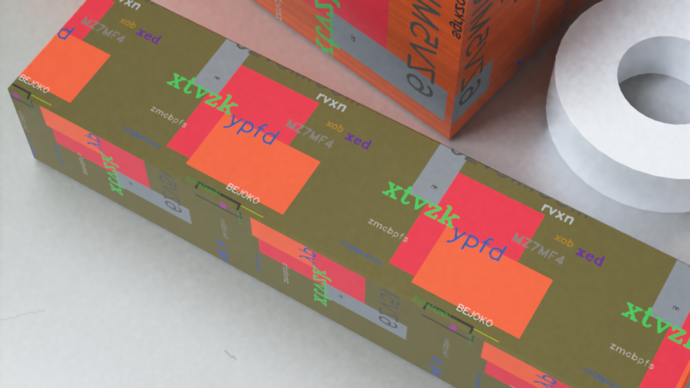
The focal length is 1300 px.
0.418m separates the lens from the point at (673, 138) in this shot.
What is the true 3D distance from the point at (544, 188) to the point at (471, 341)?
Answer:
0.087m
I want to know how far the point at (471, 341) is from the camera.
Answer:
0.364m
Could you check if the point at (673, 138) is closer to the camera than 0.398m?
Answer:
no
